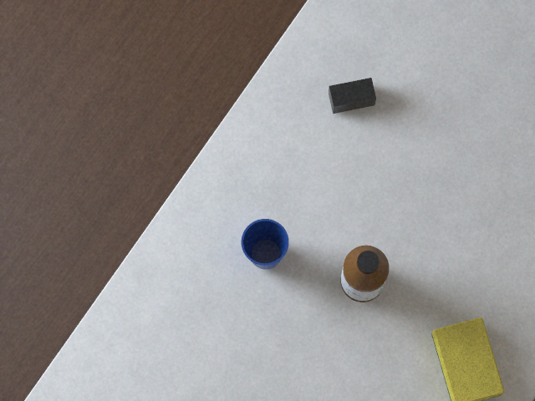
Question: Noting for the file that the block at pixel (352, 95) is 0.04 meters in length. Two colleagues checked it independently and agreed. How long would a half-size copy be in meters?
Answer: That comes to 0.02 meters.

